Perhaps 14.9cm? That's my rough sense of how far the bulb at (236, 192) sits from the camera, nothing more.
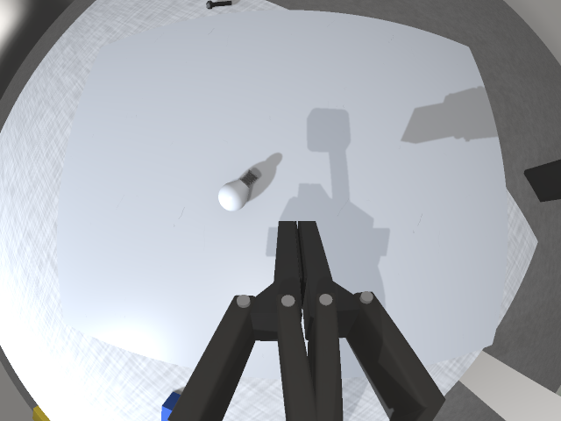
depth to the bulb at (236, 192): 19.4cm
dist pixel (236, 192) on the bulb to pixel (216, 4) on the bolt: 28.5cm
